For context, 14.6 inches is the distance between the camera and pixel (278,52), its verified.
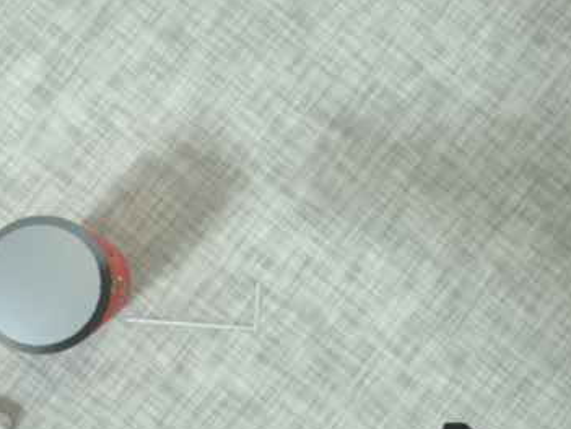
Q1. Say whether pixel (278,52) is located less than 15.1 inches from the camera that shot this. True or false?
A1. True

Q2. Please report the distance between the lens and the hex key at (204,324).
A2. About 13.6 inches

